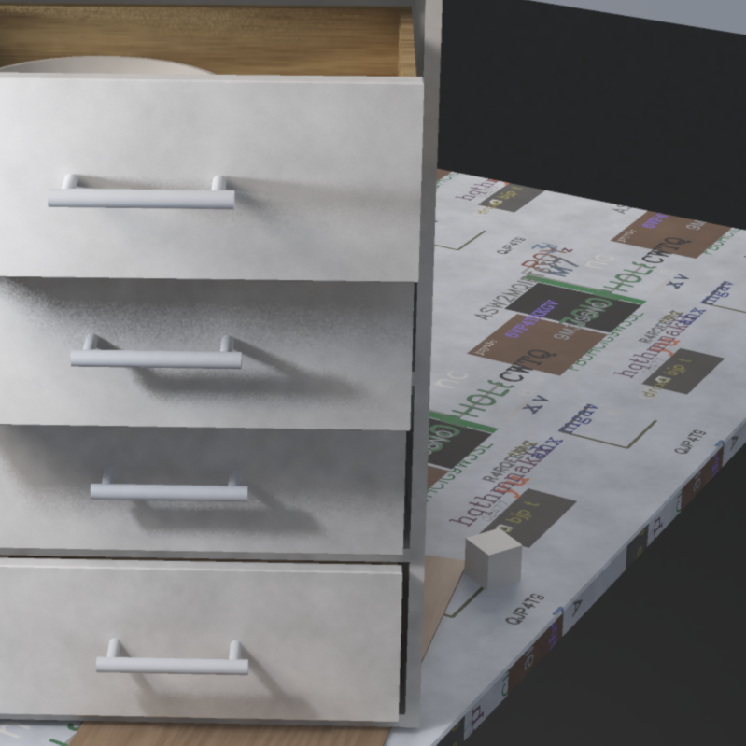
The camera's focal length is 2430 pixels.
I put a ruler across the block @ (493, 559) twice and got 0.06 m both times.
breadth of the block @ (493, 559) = 0.06 m.
